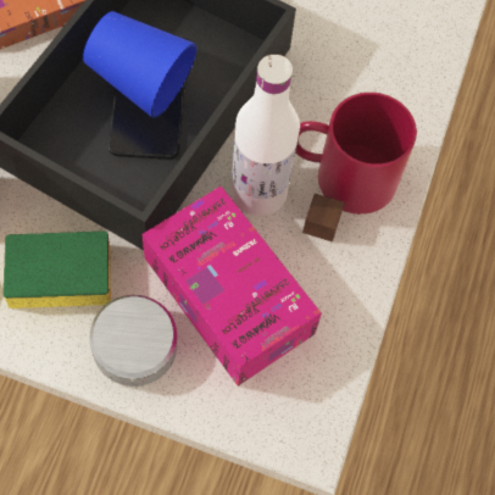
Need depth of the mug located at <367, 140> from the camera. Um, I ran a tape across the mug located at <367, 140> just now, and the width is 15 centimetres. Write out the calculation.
True size ≈ 15.0 cm (your figure)
Edge pixels: (318, 180), (413, 118)
Size in the image = √((413 − 318)² + (180 − 118)²) = 113 px
Focal length ≈ 1040 px
Distance from the camera = focal length × true size / size in the image = 1040 × 15.0 / 113 = 138.1 cm
